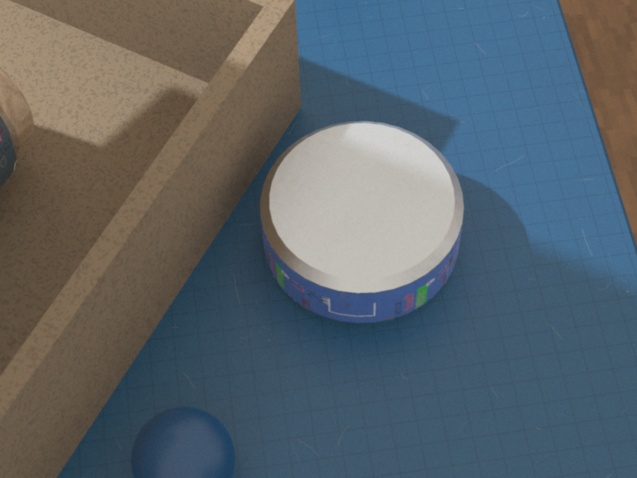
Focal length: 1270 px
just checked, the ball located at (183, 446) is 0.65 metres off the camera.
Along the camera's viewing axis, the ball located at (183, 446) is 0.65 metres out.
